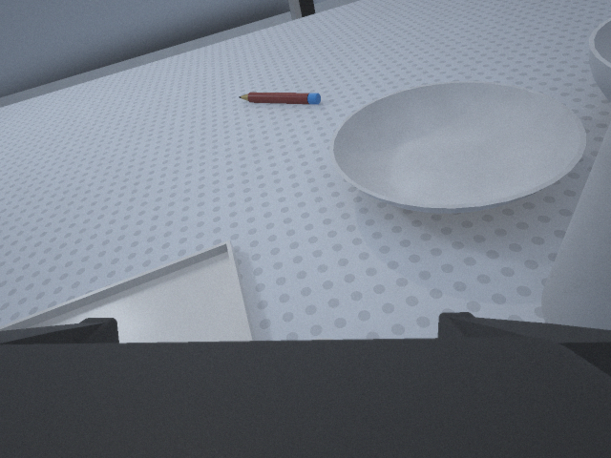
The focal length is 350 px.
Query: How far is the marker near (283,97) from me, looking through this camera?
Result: About 16.1 inches.
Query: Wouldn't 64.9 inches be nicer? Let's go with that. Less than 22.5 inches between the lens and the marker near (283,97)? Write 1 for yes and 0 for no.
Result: 1
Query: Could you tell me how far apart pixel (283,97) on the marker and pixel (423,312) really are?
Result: About 12.1 inches.
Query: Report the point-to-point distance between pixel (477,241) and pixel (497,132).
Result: About 4.4 inches.
